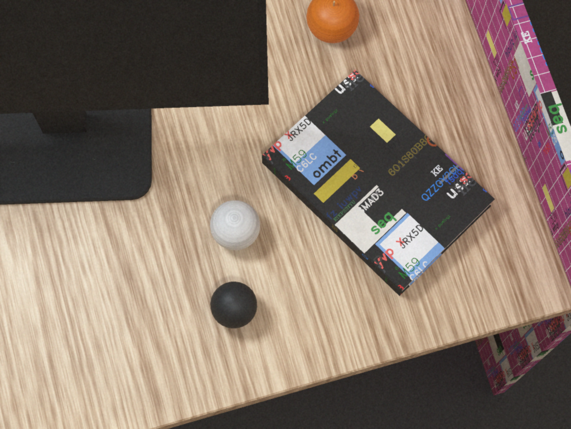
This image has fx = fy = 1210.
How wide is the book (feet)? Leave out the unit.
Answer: 0.6
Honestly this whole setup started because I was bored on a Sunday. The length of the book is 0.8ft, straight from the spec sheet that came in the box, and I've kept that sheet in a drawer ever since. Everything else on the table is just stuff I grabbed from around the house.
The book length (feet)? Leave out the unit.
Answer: 0.8
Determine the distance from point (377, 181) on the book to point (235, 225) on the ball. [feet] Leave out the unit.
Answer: 0.6
